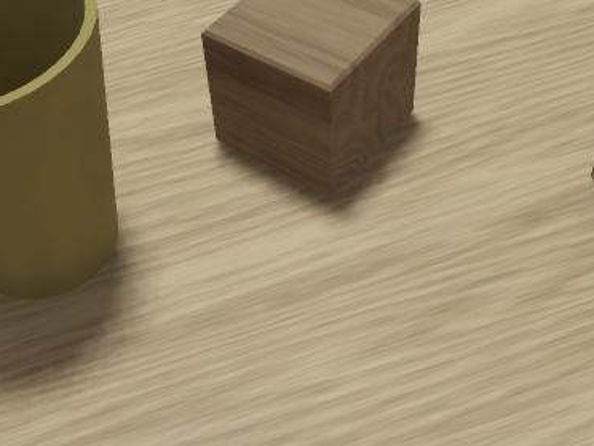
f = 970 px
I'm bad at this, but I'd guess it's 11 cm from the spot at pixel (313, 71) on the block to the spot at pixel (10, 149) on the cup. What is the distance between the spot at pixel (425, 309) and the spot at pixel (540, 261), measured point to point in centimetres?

4 cm.

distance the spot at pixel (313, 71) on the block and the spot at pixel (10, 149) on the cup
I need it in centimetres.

9 cm.

